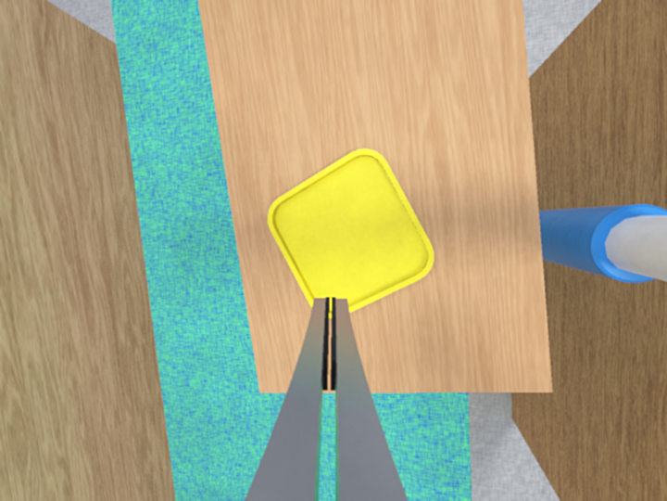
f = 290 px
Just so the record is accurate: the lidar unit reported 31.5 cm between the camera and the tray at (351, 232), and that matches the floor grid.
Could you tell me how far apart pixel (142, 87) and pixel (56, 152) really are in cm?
15.9 cm.
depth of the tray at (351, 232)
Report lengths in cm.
31.5 cm.
